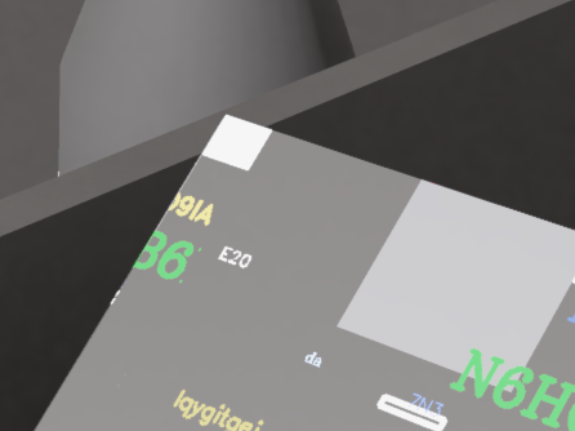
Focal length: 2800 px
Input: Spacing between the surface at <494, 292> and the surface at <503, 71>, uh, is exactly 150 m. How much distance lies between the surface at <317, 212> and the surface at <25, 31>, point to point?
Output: 3381 mm
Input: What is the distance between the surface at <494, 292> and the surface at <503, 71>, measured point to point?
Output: It looks closer to 153 mm, so I'd double-check that 150 m.
